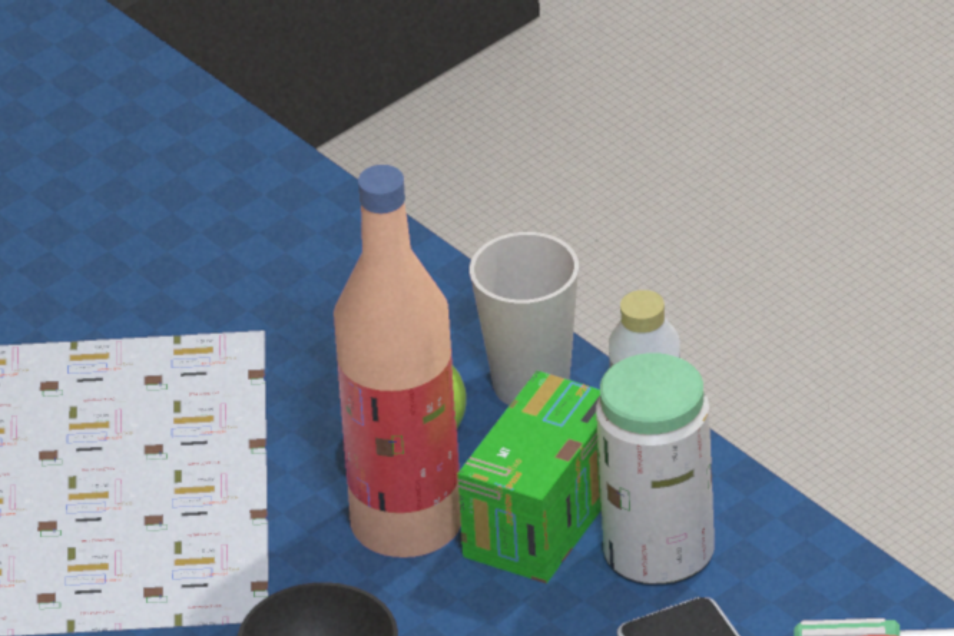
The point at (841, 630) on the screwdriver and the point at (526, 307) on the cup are 0.33 m apart.
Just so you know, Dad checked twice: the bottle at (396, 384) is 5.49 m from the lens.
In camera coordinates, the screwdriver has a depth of 5.49 m.
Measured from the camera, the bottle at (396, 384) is 5.49 m away.
